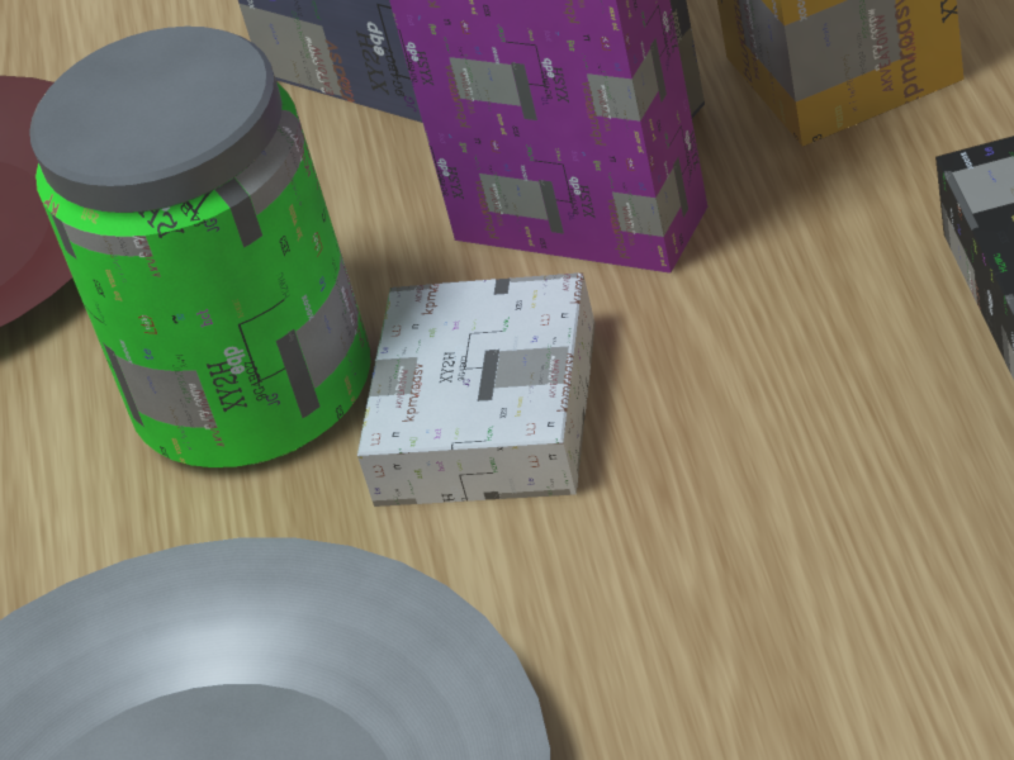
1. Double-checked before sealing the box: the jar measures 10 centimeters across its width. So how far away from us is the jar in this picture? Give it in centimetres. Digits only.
97.9
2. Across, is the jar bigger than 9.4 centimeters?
Yes
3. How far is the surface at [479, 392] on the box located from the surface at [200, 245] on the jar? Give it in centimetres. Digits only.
12.4
